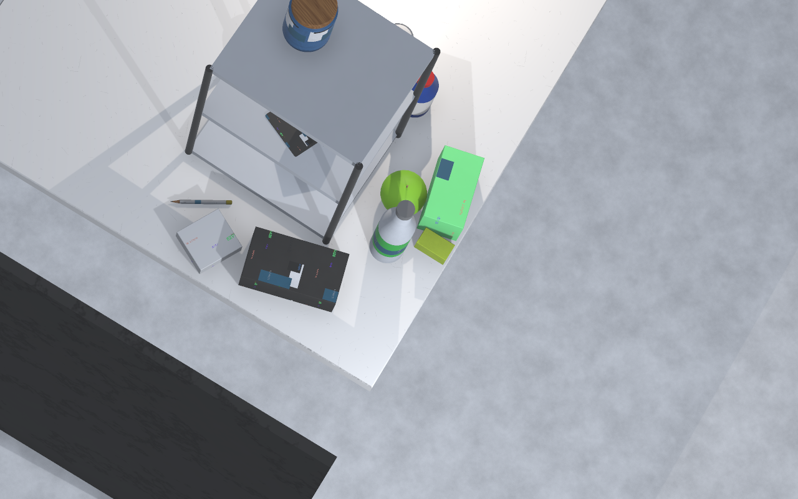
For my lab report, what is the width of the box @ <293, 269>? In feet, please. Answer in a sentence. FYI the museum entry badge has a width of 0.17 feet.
The width of the box @ <293, 269> is 0.3 feet.

